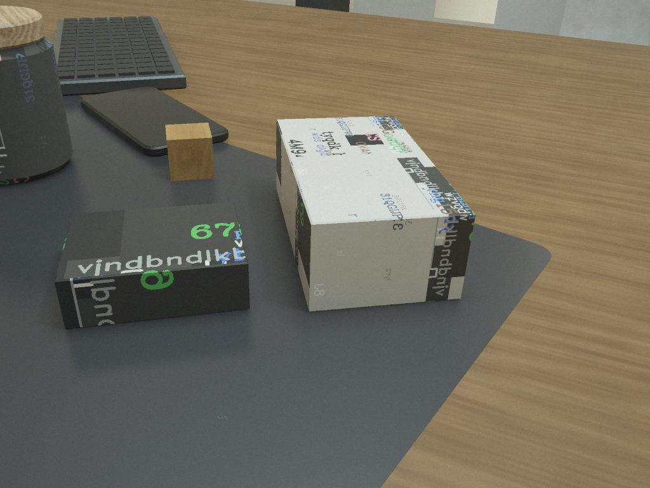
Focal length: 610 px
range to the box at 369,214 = 29 cm
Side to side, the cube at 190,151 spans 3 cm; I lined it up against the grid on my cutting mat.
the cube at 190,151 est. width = 3 cm
